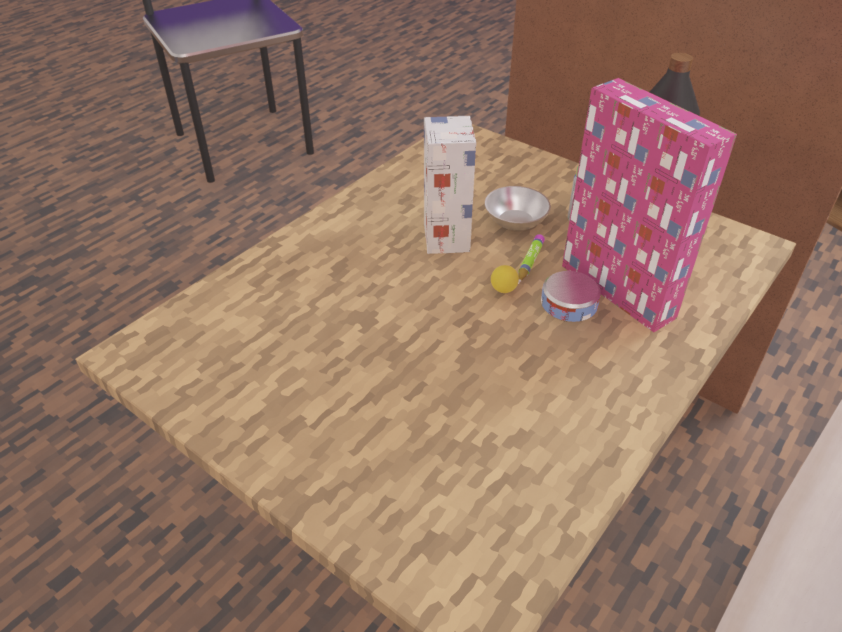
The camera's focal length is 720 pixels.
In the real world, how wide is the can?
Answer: Maybe 8.2 cm.
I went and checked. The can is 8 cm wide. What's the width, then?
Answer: It's 8 cm, as stated.
